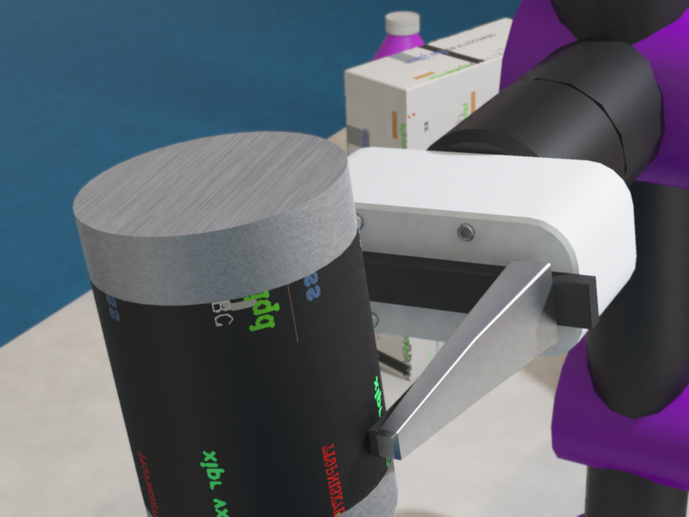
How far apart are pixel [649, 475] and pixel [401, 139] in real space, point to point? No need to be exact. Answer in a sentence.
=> Pixel [649, 475] and pixel [401, 139] are 12 in apart.
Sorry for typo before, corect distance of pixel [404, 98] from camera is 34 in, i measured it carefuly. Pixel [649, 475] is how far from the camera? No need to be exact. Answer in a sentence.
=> The depth of pixel [649, 475] is 26 in.
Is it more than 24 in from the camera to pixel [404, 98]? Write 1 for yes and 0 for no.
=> 1
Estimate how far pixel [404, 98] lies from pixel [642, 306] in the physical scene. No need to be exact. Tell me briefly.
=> Straight-line distance, pixel [642, 306] to pixel [404, 98]: 12 in.
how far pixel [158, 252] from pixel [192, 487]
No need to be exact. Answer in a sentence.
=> The vector from pixel [158, 252] to pixel [192, 487] has a length of 2 in.
